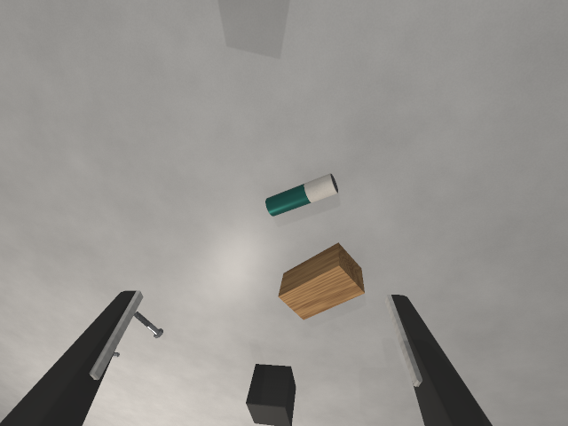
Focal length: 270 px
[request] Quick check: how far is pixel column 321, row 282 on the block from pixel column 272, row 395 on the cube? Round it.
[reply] 17 cm
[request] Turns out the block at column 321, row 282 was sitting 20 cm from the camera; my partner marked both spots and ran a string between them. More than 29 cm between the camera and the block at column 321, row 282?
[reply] No
